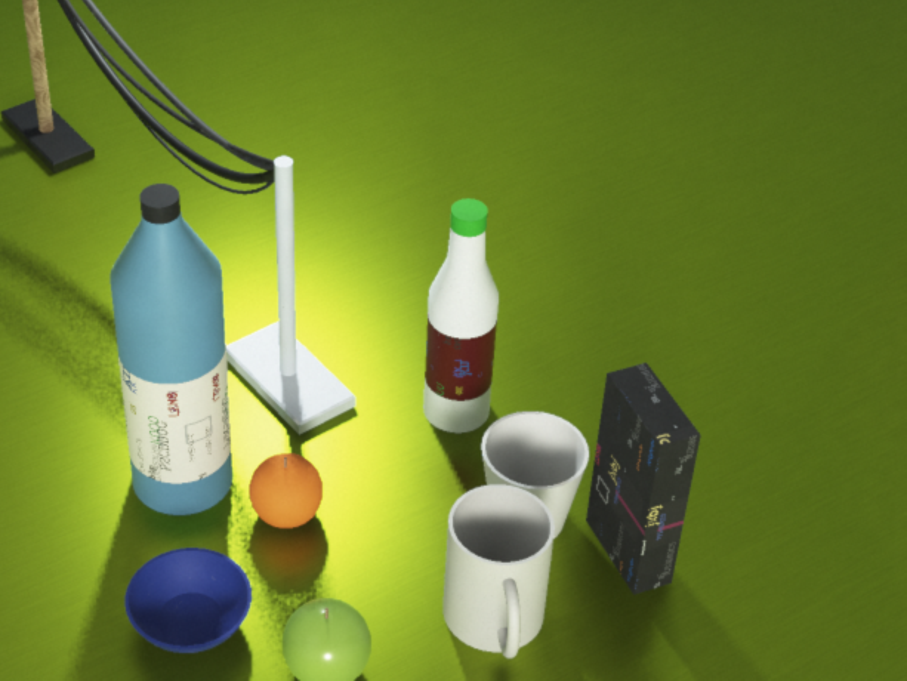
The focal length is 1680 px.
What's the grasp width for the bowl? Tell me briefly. Somewhere near 0.3 feet.
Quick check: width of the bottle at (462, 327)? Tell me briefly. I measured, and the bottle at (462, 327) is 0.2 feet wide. It's 0.2 feet.
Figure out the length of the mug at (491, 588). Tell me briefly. 0.4 feet.
